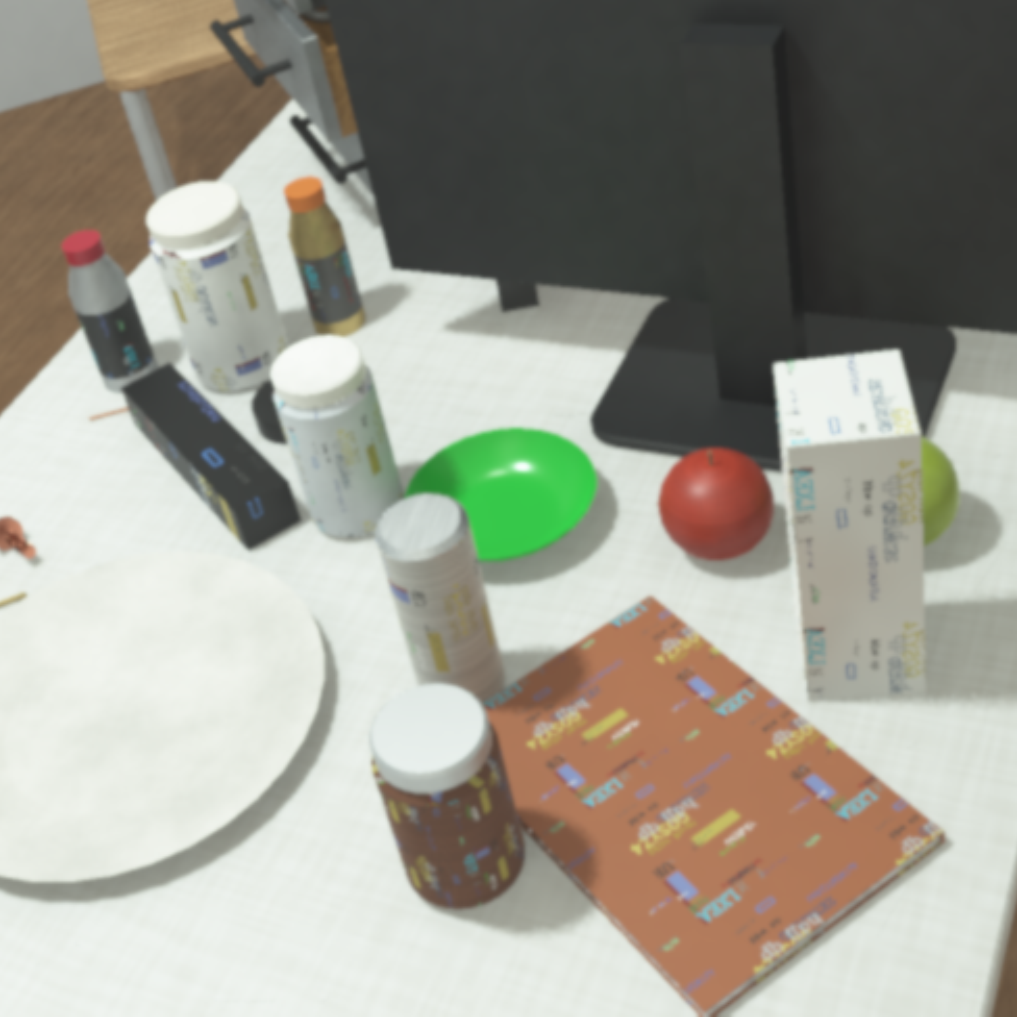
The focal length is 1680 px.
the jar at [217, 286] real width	7.4 cm
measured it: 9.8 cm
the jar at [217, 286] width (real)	9.8 cm
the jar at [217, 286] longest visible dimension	21.1 cm
